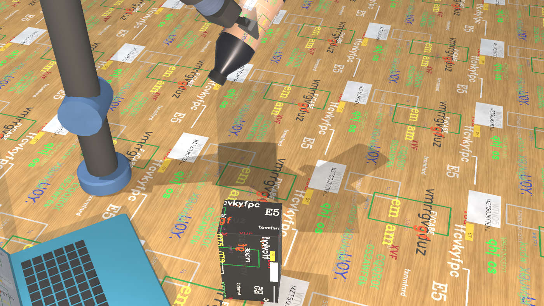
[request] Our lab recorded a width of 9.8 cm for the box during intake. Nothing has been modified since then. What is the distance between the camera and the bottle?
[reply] 94.5 cm
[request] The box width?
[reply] 9.8 cm
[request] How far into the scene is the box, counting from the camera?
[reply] 89.9 cm
